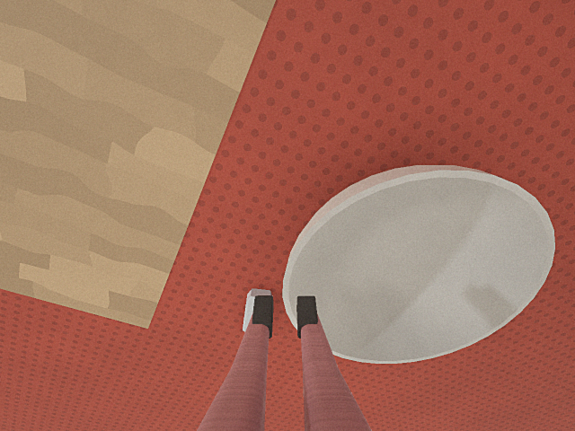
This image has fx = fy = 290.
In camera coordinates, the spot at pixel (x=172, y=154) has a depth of 15.1 cm.
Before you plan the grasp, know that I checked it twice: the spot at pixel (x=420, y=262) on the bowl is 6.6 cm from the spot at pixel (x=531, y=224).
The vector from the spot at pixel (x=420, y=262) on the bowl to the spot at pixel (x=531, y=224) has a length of 6.6 cm.
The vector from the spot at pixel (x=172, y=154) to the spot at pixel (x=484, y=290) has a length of 19 cm.
